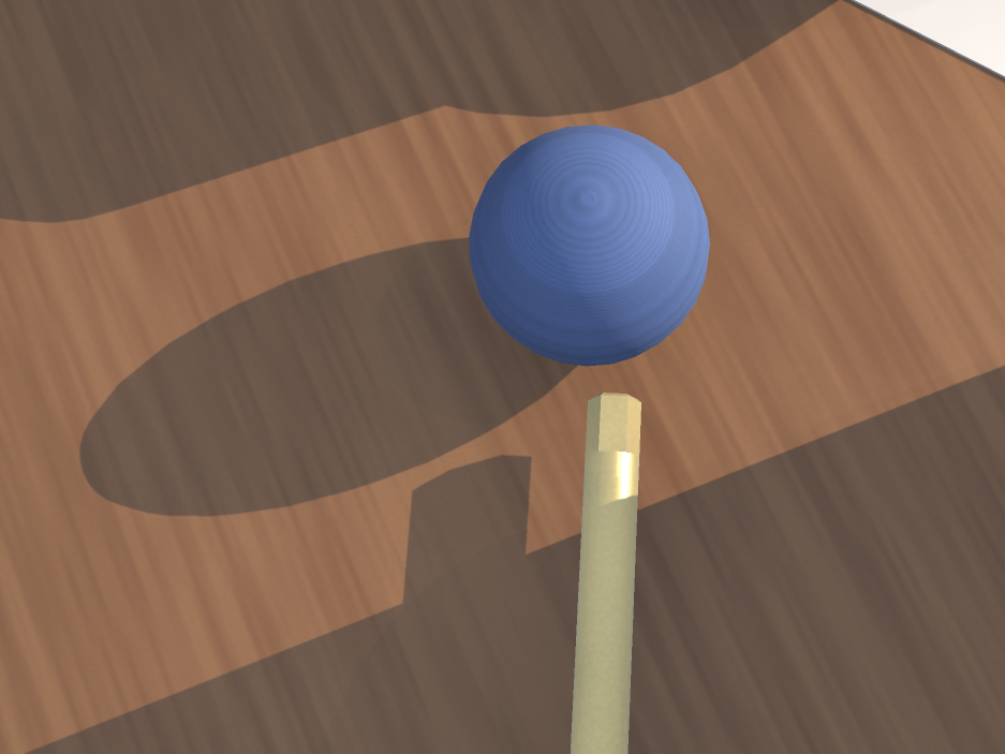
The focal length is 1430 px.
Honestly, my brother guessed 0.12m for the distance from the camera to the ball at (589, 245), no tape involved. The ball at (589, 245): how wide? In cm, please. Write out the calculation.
Depth ≈ 22.9 cm
Edge pixels: (476, 279), (704, 210)
Size in the image = √((704 − 476)² + (279 − 210)²) = 238 px
Real size = depth × size in the image ÷ focal length = 22.9 × 238 ÷ 1430 = 3.8 cm
